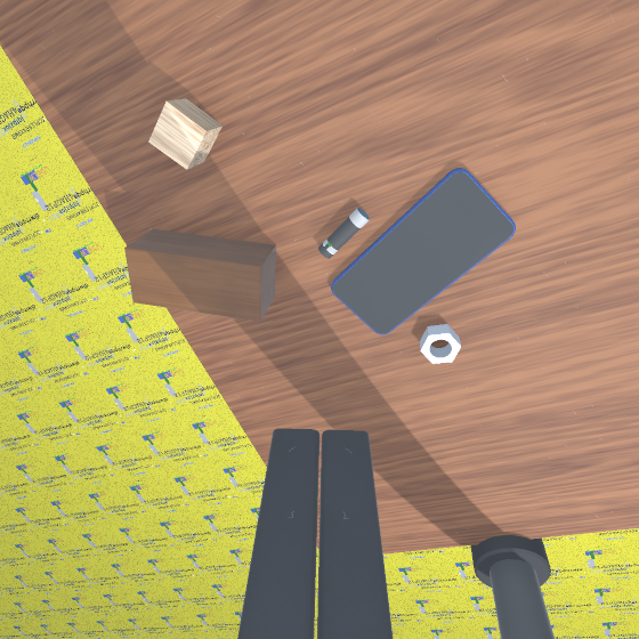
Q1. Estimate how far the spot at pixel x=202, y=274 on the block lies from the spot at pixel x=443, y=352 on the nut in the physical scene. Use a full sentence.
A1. Taking depth into account, the spot at pixel x=443, y=352 on the nut and the spot at pixel x=202, y=274 on the block are 23.3 centimeters apart.

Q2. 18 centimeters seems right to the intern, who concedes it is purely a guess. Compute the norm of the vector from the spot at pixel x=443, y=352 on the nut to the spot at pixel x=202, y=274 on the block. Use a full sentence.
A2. Between the spot at pixel x=443, y=352 on the nut and the spot at pixel x=202, y=274 on the block, the distance is 23.3 centimeters.

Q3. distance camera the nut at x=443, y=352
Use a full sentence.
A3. The nut at x=443, y=352 has a depth from the camera of 41.9 centimeters.

